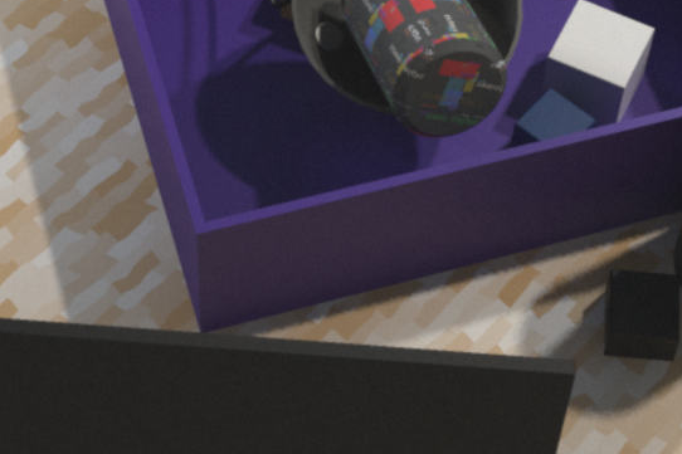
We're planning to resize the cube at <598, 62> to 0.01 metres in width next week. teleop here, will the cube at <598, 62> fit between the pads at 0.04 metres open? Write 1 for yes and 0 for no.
0
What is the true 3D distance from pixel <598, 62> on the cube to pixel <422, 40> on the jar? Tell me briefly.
Around 0.18 metres, point to point.
